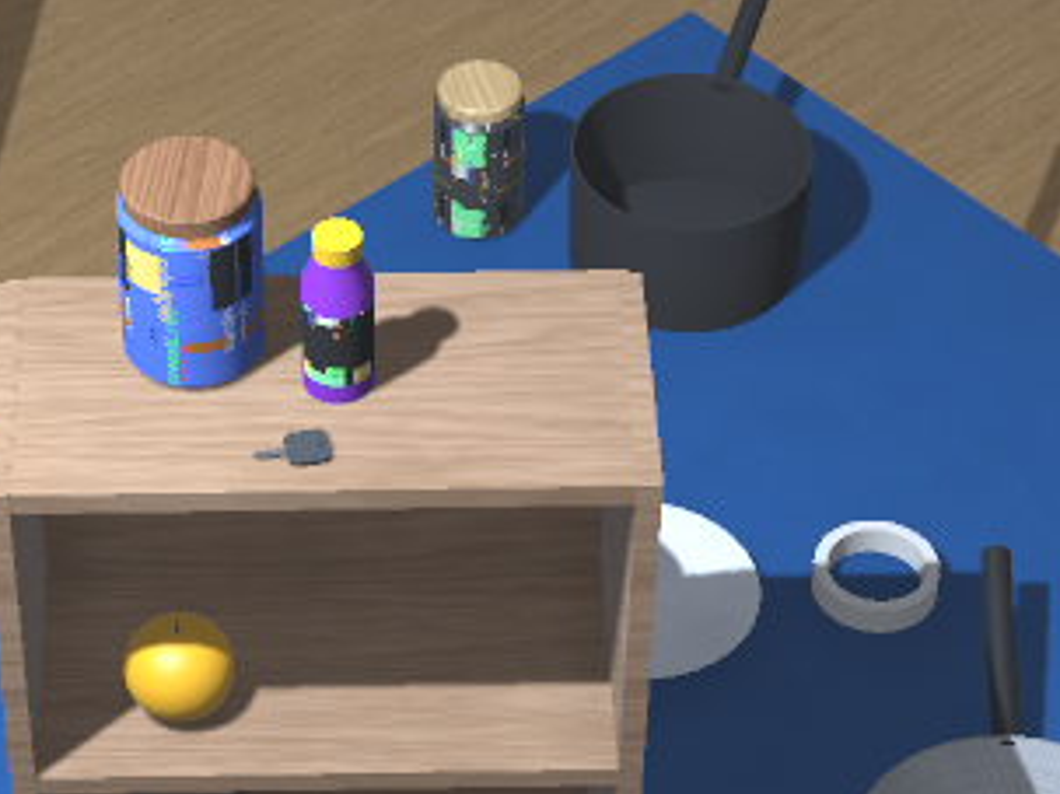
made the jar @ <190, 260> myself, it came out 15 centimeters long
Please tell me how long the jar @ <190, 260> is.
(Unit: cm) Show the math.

True size ~ 15.0 cm (your figure)
So the length is 15.0 cm.
